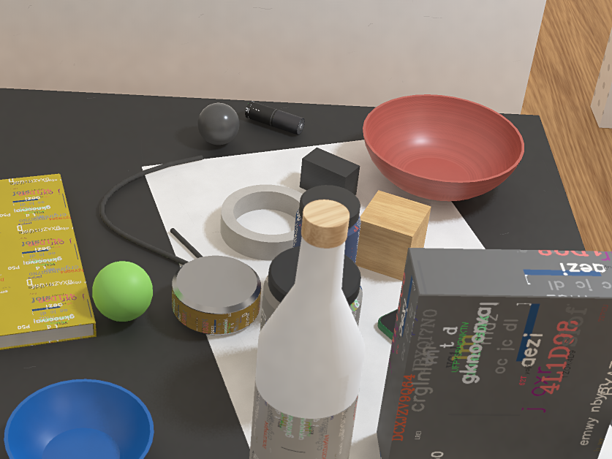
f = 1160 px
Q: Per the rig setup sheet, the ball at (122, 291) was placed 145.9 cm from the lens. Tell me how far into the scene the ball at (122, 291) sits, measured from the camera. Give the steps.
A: Distance from the camera = 145.9 cm, as given
There's nothing to calculate: the depth is 145.9 cm.
